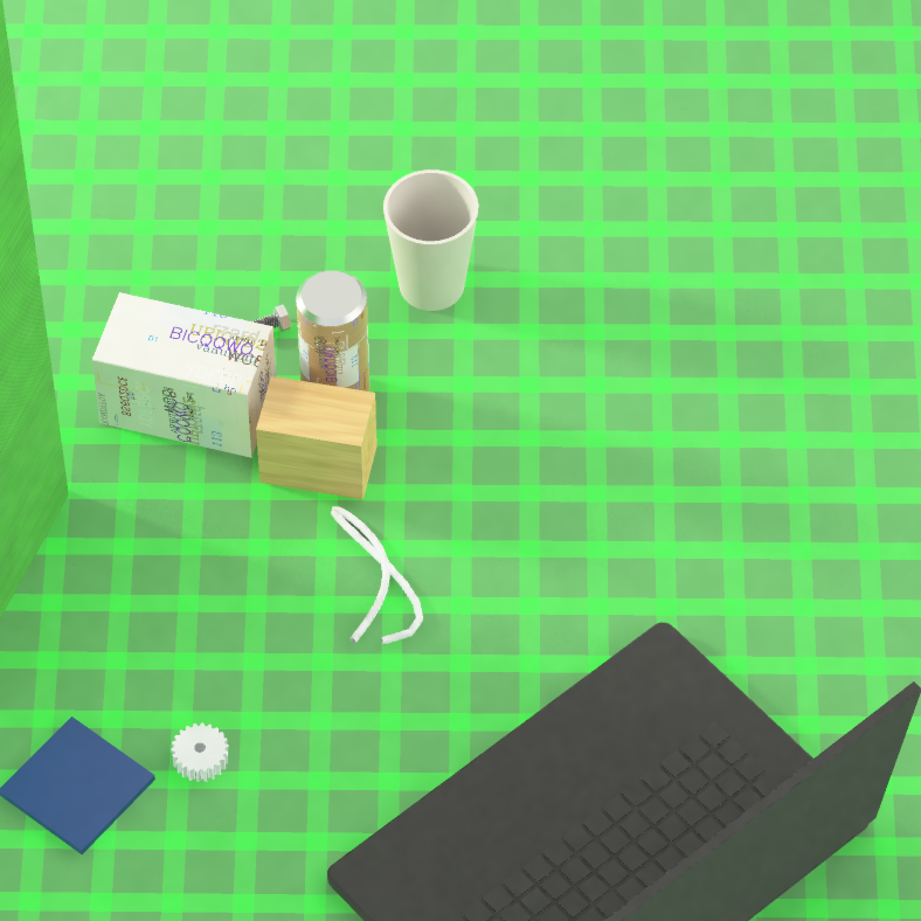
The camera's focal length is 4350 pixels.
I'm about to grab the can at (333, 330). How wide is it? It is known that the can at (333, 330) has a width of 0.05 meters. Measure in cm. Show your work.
Actual size ~ 5.0 cm (from the question)
Answer: 5.0 cm
